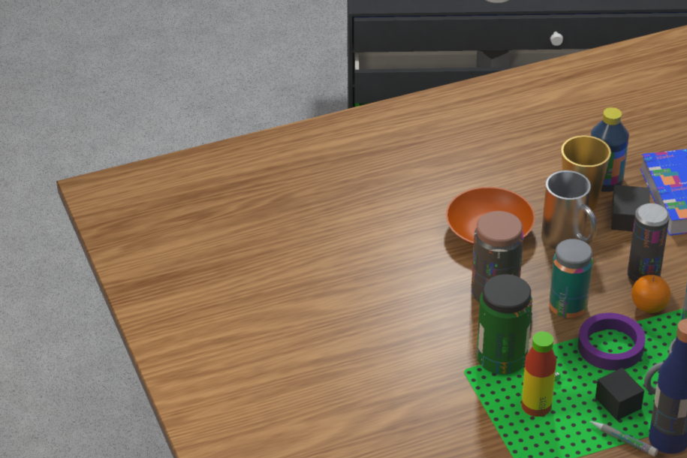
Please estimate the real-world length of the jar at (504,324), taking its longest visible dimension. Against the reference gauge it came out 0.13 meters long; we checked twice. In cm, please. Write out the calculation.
Physical size = 13.0 cm (as stated)
So the length is 13.0 cm.
